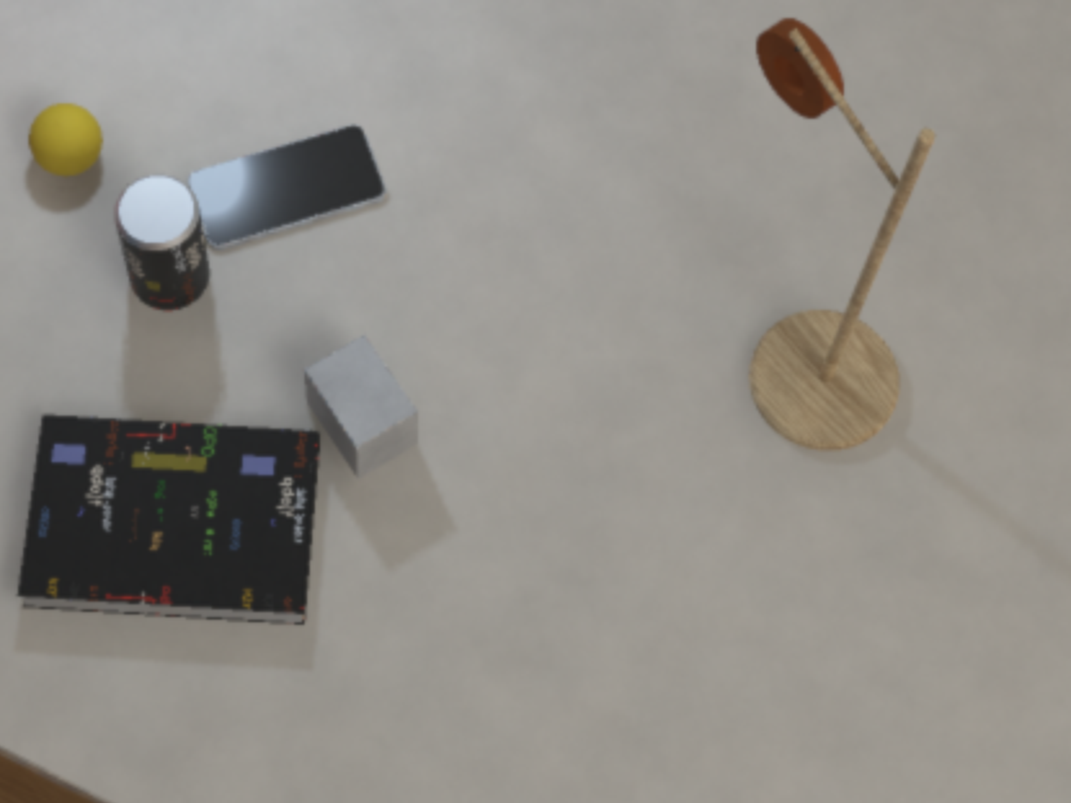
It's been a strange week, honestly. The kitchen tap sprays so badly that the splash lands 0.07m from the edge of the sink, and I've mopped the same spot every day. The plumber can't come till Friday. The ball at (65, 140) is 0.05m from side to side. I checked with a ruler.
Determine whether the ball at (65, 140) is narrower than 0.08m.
Yes
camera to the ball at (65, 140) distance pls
1.65m
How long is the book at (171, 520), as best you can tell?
0.19m
